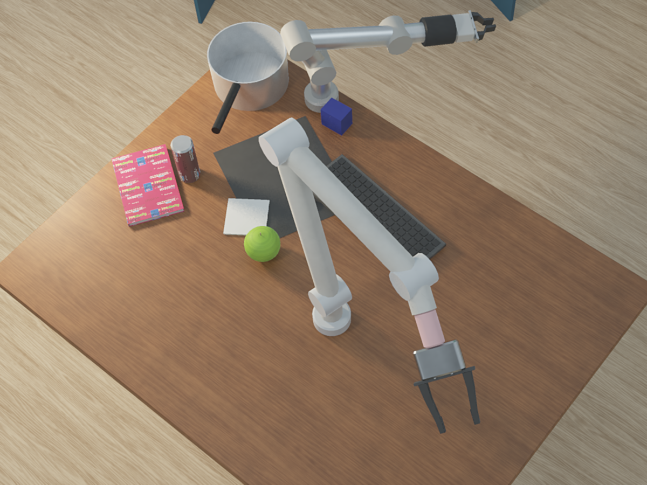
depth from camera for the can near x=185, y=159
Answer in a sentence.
Relative to the camera, the can near x=185, y=159 sits at a depth of 2.65 m.

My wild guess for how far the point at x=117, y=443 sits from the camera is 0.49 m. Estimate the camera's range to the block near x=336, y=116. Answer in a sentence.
The range from the camera to the block near x=336, y=116 is 2.75 m.

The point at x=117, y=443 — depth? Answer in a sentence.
The z-distance from the camera to the point at x=117, y=443 is 3.31 m.

